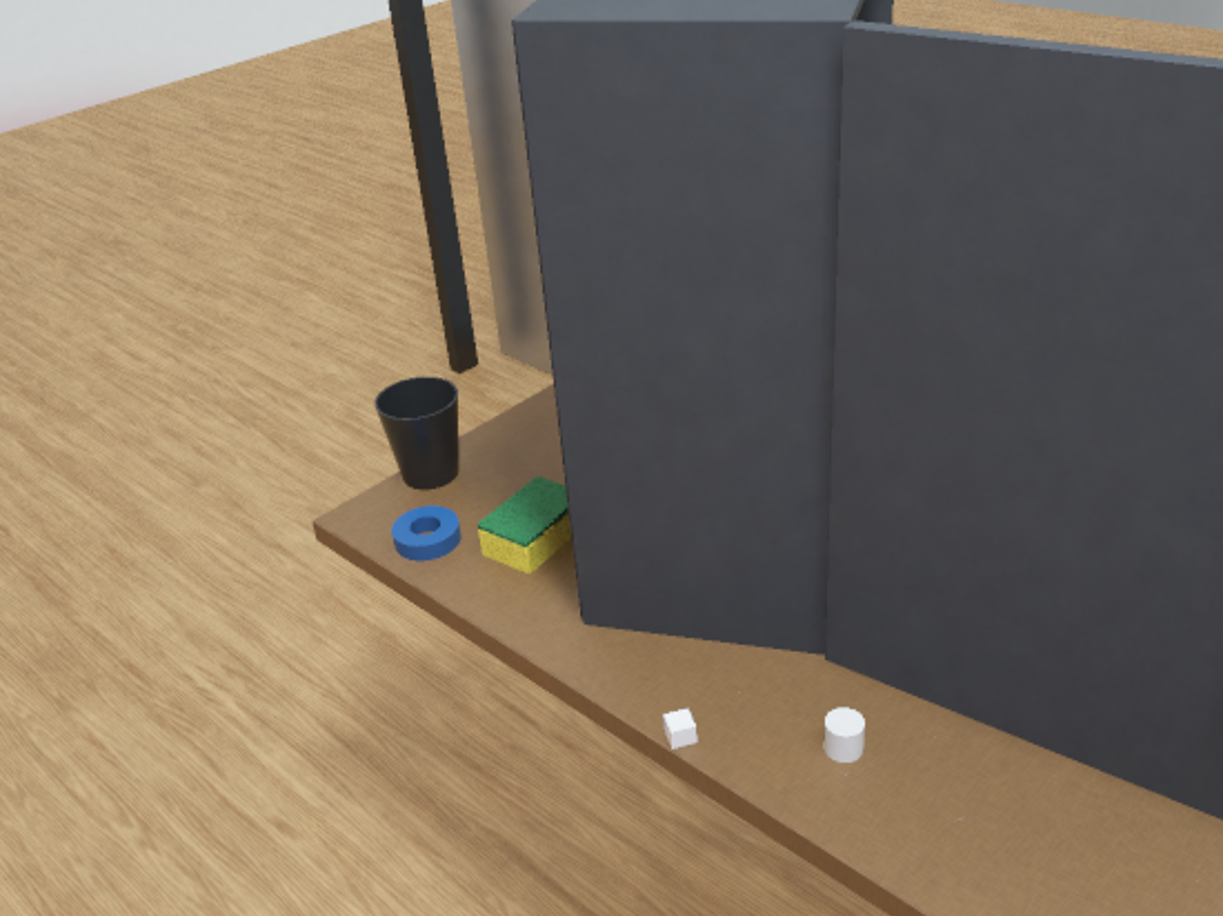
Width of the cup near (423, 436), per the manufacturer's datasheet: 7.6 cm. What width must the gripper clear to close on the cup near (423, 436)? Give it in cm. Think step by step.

Actual size ≈ 7.6 cm (as stated)
So the width is 7.6 cm.
